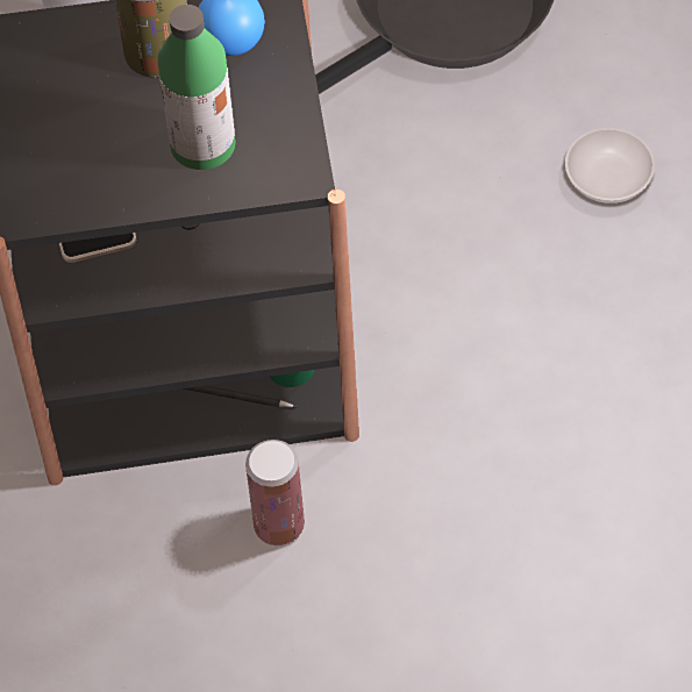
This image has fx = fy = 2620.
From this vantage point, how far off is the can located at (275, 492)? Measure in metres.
2.62 meters
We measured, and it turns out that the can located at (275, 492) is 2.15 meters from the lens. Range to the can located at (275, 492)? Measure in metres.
2.15 meters
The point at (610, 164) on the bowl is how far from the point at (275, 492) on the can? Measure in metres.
0.5 meters
